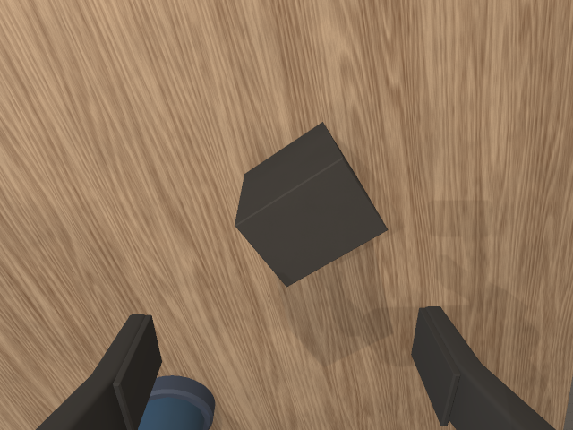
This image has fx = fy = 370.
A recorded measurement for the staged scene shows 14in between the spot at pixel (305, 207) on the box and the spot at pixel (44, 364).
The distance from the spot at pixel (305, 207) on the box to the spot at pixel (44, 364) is 14in.
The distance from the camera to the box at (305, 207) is 8.5in.
